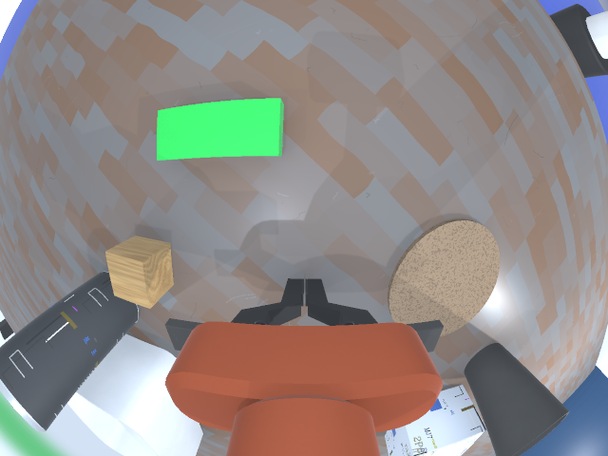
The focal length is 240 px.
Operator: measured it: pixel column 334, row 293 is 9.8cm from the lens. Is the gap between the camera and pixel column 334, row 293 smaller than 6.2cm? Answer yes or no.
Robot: No.
